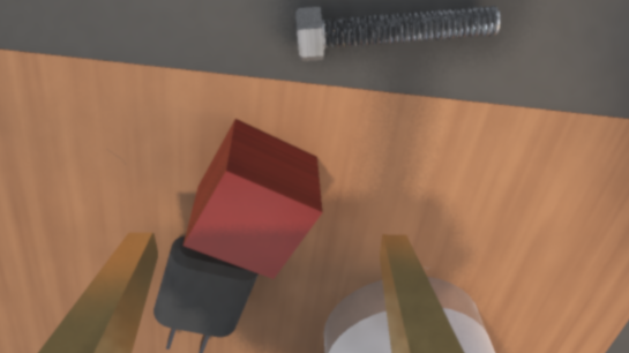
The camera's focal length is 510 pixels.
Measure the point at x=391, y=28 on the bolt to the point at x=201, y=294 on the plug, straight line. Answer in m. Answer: About 0.106 metres.
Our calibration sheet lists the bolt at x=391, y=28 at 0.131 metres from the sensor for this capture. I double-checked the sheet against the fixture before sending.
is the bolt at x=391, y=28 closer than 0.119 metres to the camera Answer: No.
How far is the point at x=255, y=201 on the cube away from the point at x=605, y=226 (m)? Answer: About 0.131 metres.
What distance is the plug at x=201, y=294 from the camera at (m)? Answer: About 0.173 metres.
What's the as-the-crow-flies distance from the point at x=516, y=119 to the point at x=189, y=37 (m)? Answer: About 0.101 metres.
